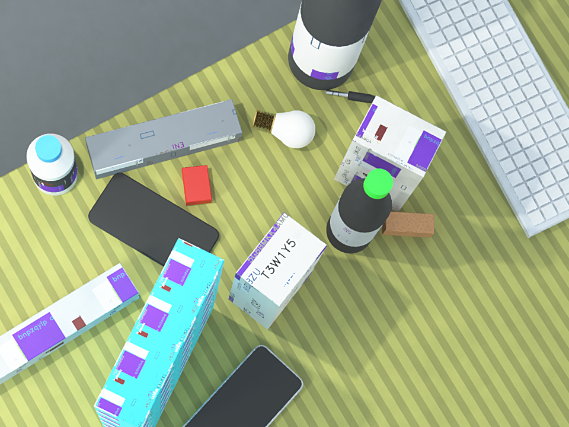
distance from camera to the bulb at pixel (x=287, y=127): 1.6 m
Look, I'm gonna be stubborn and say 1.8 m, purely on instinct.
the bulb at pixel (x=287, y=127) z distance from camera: 1.6 m
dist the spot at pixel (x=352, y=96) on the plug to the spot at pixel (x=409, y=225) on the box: 0.2 m
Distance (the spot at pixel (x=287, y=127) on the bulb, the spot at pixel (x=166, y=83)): 0.8 m
